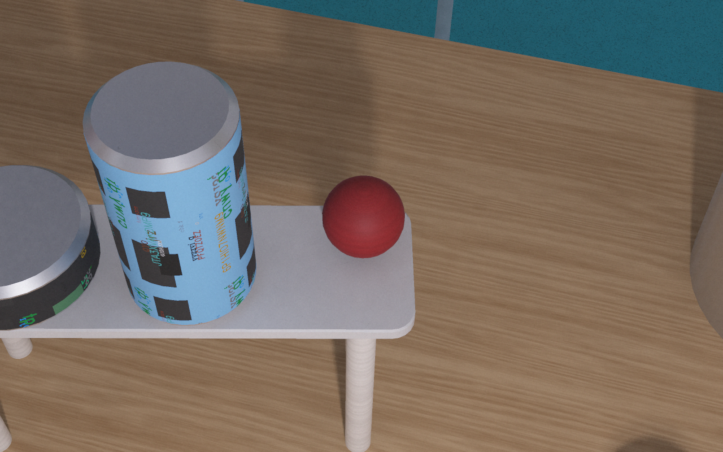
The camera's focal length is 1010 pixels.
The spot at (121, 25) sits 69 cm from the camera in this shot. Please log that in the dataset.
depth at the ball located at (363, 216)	40.7 cm.
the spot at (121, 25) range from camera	69 cm.
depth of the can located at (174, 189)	34.1 cm.
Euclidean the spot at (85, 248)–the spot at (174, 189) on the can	8.2 cm.
